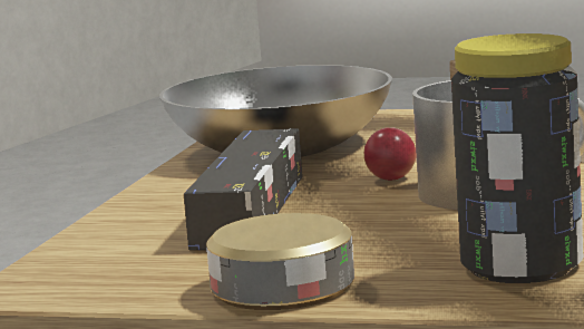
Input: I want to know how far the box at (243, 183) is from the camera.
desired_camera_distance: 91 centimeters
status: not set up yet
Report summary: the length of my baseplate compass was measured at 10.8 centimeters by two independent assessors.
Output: About 93.3 centimeters from the camera.
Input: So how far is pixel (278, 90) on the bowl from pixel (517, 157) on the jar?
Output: About 51.9 centimeters, straight-line.
